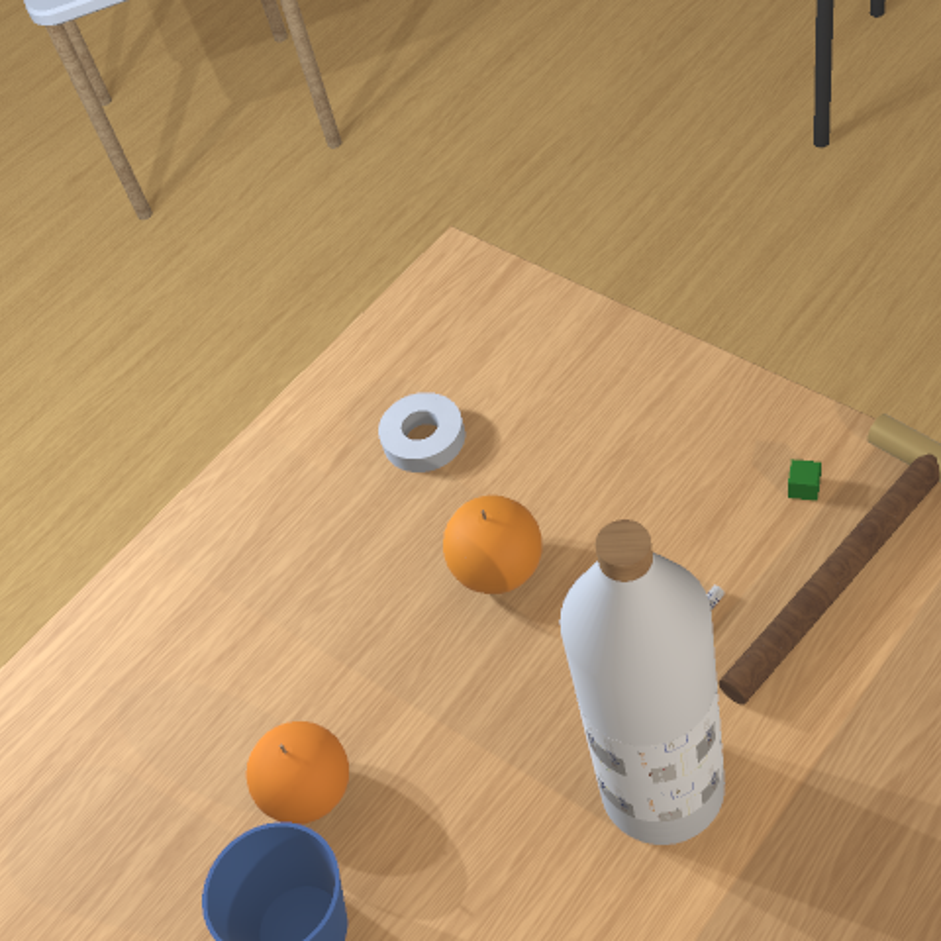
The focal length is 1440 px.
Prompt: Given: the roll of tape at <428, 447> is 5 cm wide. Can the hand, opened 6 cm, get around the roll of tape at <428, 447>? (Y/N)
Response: Y

